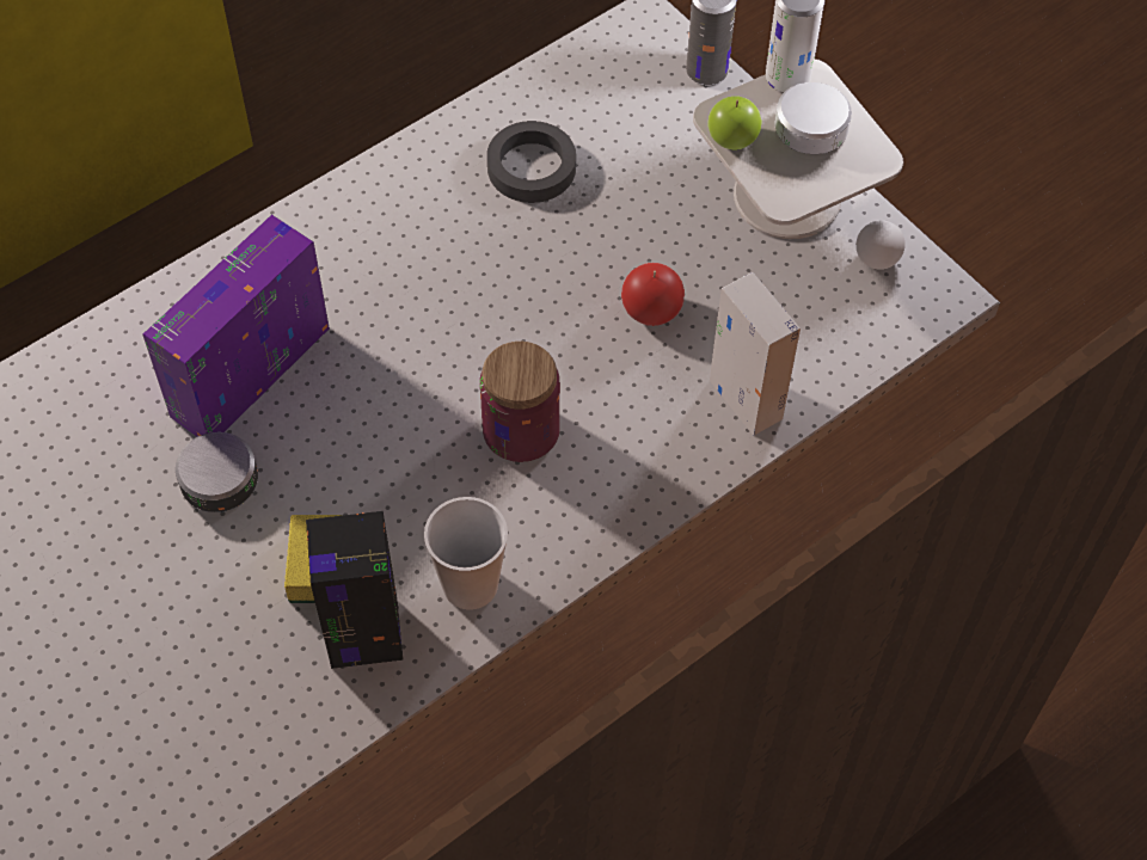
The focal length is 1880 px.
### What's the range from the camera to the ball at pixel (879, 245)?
2.16m

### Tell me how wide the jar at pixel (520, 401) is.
0.08m

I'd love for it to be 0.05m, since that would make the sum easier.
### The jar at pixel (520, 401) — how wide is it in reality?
0.08m

